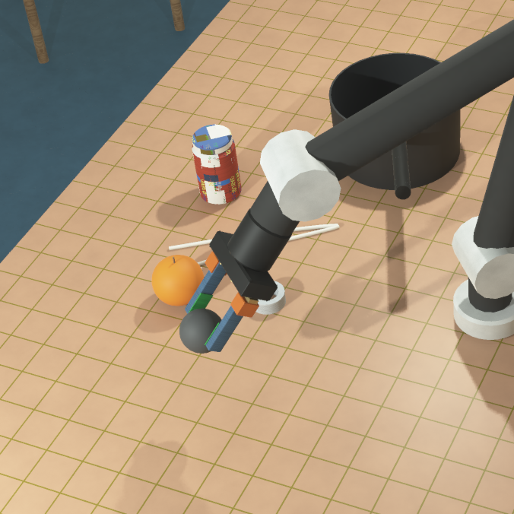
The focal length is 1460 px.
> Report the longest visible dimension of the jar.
About 12 centimeters.
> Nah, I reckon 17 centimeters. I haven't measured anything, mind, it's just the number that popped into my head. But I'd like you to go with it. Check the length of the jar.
About 12 centimeters.
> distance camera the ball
About 181 centimeters.
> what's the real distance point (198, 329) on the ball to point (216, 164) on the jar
About 40 centimeters.
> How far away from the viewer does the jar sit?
About 215 centimeters.
